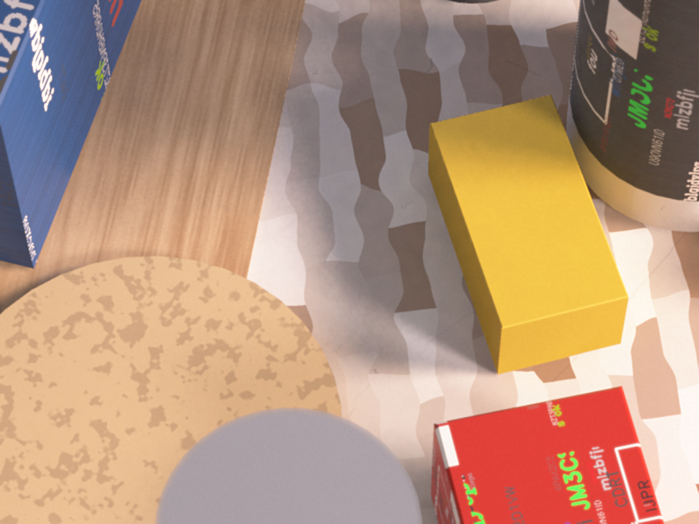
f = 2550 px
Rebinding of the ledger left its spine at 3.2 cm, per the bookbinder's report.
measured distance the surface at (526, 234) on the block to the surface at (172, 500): 34.7 cm.
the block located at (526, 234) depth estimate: 62.8 cm.
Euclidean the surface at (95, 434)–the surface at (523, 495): 11.3 cm.
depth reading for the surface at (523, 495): 57.6 cm.
